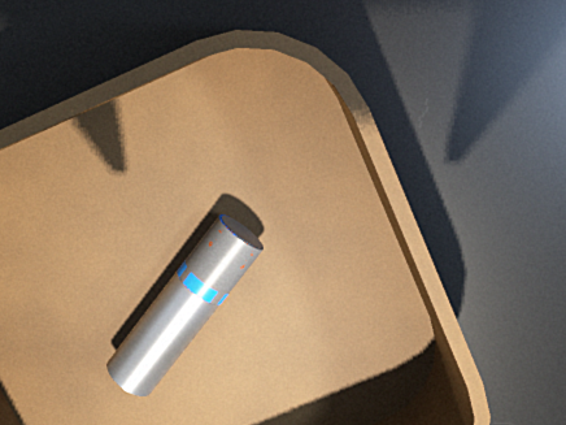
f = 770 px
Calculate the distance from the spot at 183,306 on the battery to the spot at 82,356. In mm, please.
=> 50 millimeters
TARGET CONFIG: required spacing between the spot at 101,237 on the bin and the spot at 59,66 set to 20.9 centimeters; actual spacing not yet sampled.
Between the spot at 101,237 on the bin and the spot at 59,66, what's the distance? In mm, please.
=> 58 millimeters
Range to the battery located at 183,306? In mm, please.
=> 248 millimeters
